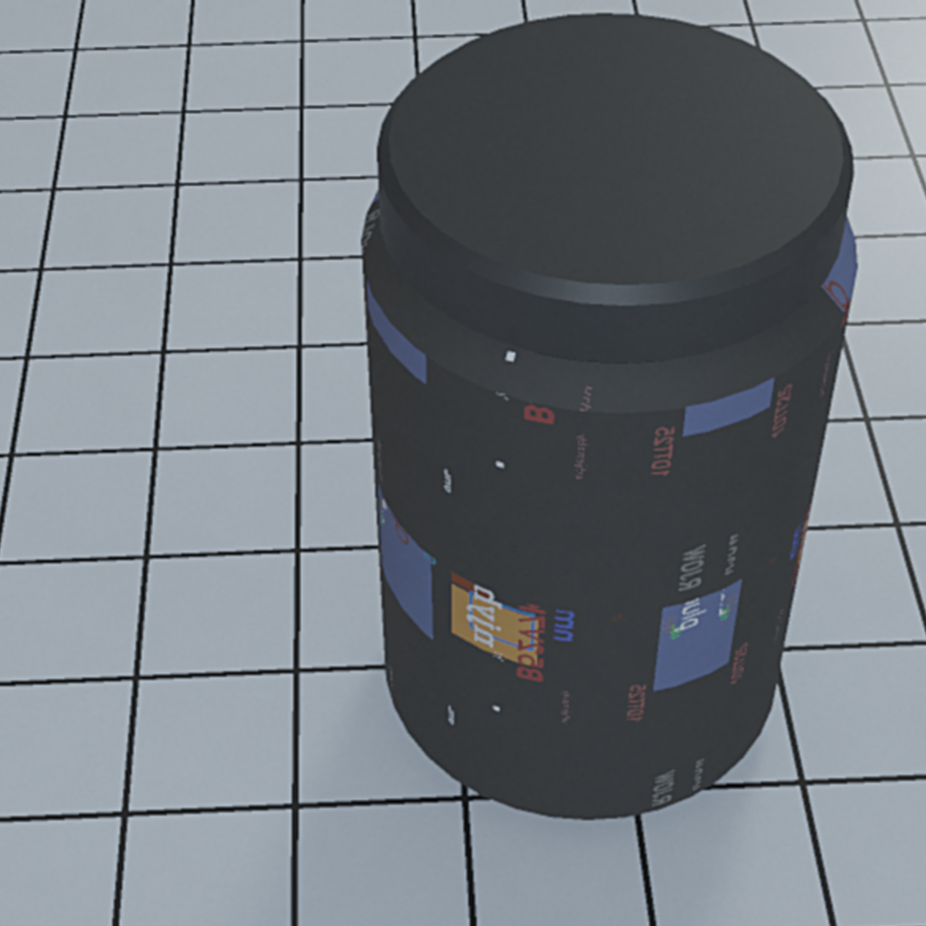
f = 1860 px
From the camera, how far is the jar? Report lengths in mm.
271 millimeters
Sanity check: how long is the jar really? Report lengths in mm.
146 millimeters
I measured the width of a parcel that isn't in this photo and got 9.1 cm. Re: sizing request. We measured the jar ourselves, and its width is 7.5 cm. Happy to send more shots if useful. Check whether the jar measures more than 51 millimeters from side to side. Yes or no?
yes
